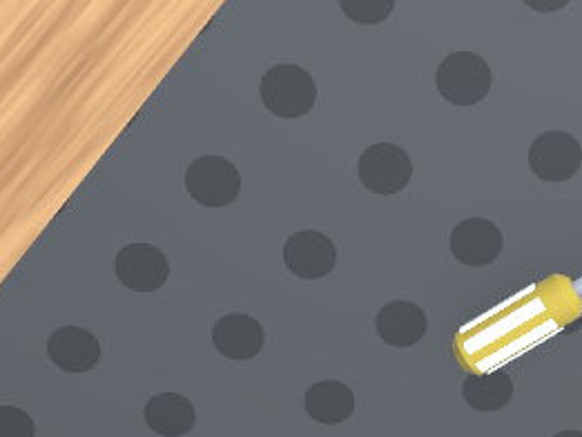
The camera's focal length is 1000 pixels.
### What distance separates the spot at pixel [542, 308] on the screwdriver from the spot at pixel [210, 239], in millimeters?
104 mm

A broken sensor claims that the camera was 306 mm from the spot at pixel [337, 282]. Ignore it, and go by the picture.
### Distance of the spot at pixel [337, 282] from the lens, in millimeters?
319 mm

